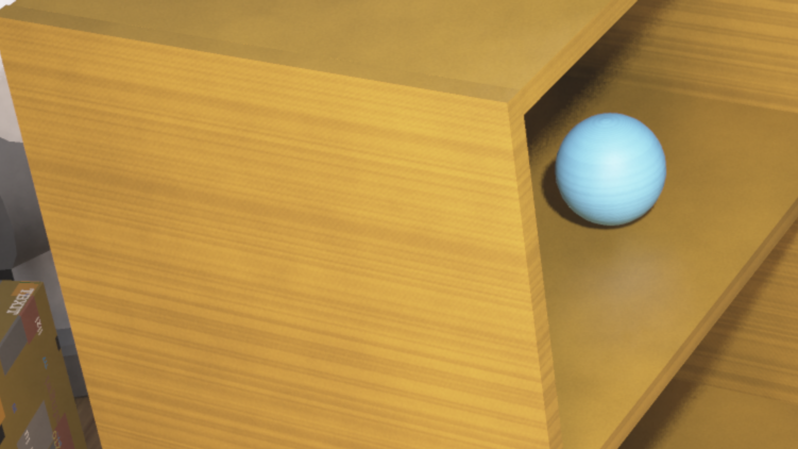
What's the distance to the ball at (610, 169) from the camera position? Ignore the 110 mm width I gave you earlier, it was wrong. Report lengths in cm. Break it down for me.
Physical size ≈ 3.9 cm
Edge pixels: (571, 208), (649, 130)
Size in the image = √((649 - 571)² + (208 - 130)²) = 110 px
Focal length ≈ 2420 px
Depth = focal length · physical size / size in the image = 2420 · 3.9 / 110 = 85.8 cm
